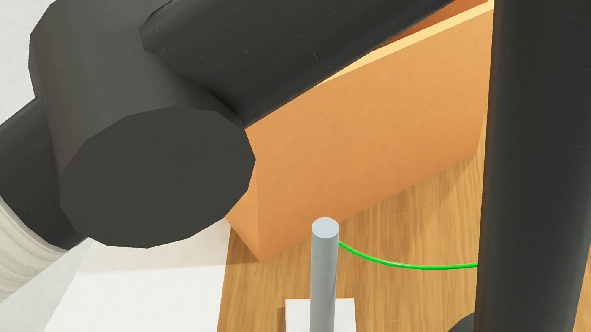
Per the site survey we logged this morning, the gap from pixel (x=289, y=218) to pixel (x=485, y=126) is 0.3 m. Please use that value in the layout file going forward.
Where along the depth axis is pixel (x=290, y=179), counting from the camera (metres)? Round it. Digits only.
0.98
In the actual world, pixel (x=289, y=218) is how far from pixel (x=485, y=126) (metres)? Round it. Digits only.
0.3
